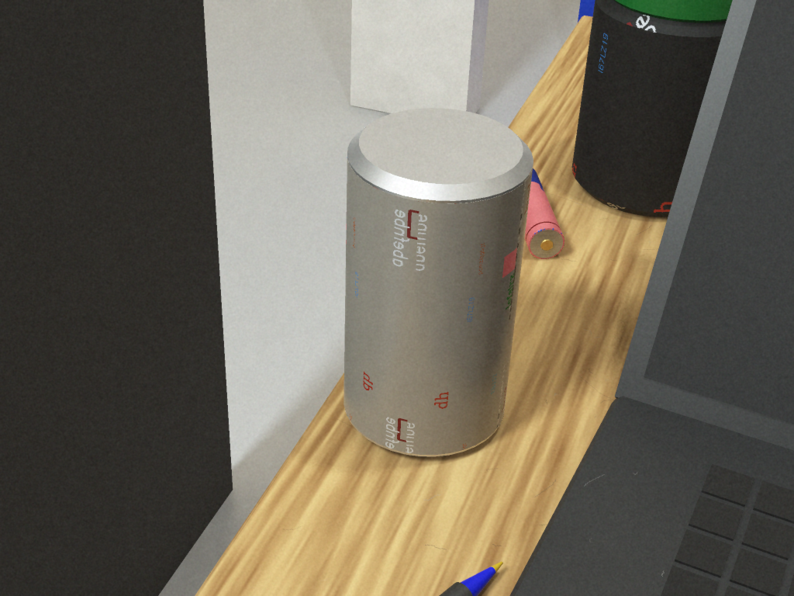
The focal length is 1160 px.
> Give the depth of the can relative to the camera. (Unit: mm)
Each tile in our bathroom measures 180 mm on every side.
402
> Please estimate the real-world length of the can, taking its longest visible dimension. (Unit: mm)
132
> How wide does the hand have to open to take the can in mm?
63
